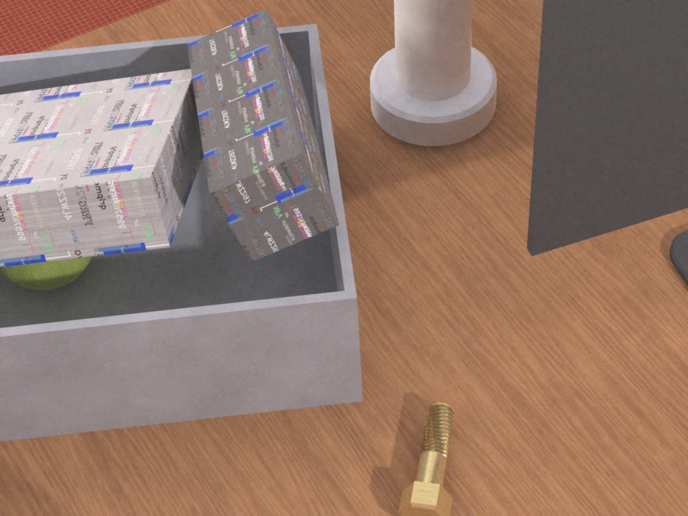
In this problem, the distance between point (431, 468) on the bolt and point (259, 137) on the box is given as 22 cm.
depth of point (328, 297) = 90.7 cm.
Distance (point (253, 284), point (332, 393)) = 11.4 cm.
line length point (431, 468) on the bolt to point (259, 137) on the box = 22 cm.
